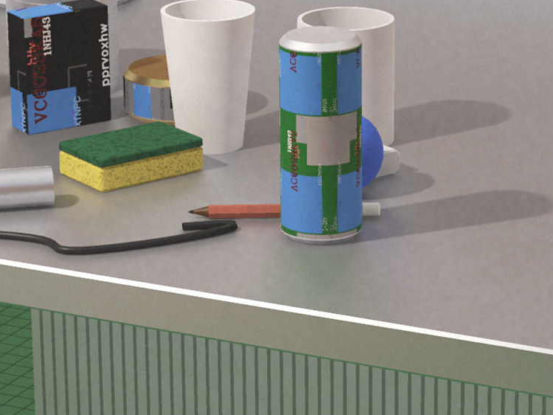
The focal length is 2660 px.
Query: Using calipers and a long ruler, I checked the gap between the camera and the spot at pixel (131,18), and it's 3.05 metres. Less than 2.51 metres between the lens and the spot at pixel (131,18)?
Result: no
